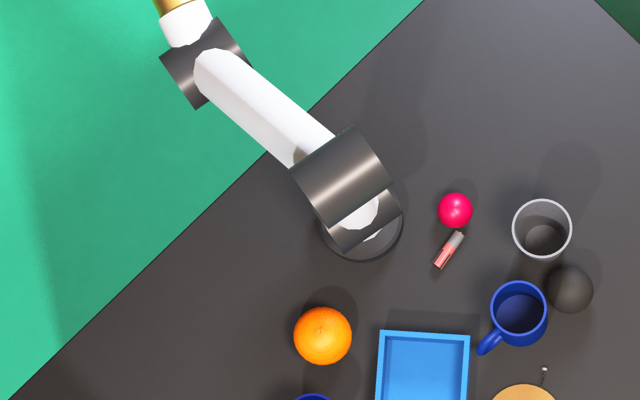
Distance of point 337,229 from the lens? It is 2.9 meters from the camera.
Relative to the camera, point 337,229 sits at a depth of 2.9 meters.
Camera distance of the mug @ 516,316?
The mug @ 516,316 has a depth from the camera of 3 meters.
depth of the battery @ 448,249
In camera coordinates, the battery @ 448,249 has a depth of 3.01 meters.
